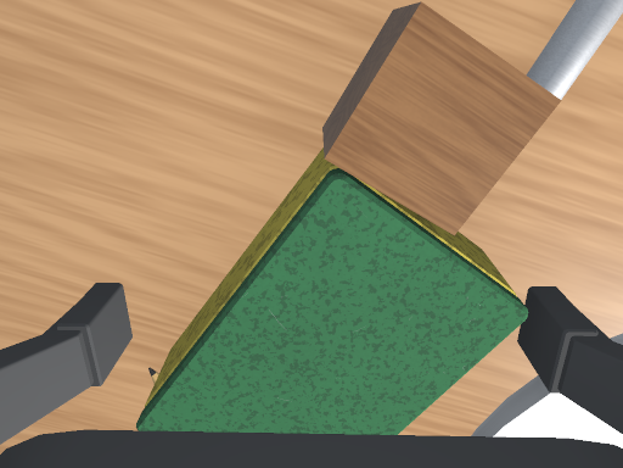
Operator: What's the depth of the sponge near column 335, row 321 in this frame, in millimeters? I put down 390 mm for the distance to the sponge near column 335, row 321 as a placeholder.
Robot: It's 112 mm away.
